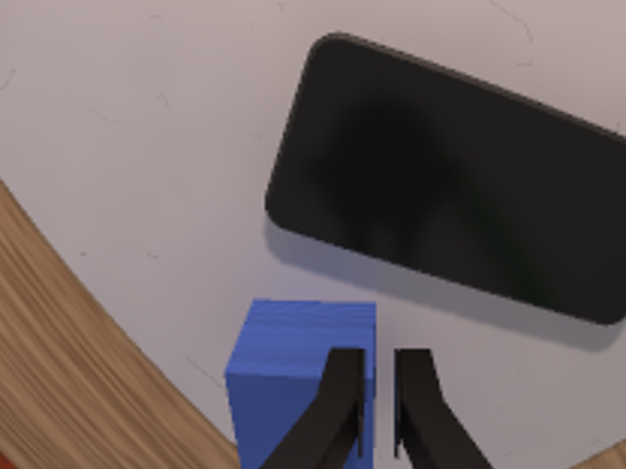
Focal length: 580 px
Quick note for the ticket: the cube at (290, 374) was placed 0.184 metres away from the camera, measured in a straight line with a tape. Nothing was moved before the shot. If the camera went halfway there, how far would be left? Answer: 0.092 metres.
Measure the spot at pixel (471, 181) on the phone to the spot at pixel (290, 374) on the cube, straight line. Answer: 0.087 metres.
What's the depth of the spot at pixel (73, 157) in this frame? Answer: 0.214 metres.
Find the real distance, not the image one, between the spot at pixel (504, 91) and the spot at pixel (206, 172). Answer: 0.108 metres.
